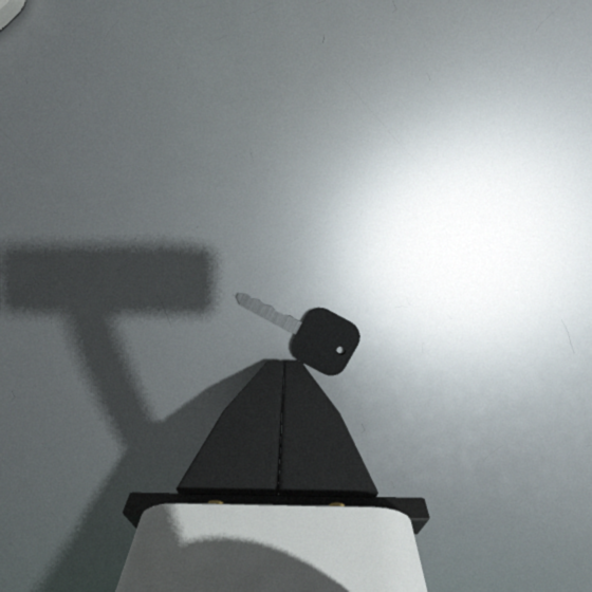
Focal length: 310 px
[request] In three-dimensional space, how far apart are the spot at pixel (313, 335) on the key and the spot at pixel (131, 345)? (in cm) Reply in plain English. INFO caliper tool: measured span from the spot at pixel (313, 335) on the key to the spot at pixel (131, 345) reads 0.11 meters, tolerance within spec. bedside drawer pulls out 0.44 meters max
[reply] From what you told me, 11 cm.
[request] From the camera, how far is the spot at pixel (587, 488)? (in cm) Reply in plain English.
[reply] 17.1 cm from the camera.
